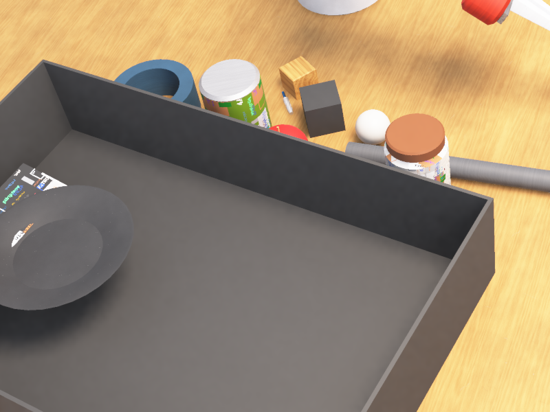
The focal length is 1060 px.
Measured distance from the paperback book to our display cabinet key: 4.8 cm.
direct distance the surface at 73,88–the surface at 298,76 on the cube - 28.2 cm
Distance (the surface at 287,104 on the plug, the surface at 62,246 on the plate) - 35.6 cm
